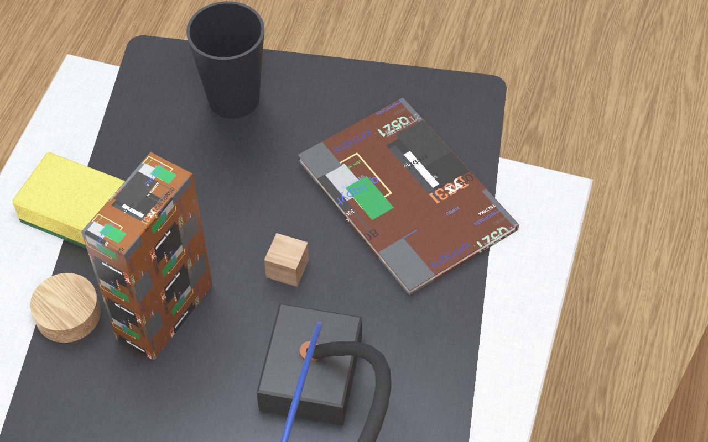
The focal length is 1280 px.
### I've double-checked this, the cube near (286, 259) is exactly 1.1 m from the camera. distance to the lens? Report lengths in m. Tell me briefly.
That's 1.1 m.

